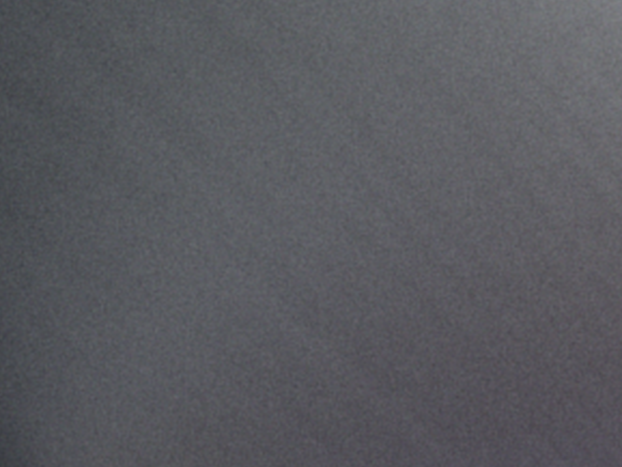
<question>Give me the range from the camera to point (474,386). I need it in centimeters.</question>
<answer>Around 9.8 centimeters.</answer>
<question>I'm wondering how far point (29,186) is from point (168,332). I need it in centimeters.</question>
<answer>Around 1.3 centimeters.</answer>
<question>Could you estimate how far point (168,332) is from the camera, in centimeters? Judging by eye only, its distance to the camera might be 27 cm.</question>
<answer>Around 8.8 centimeters.</answer>
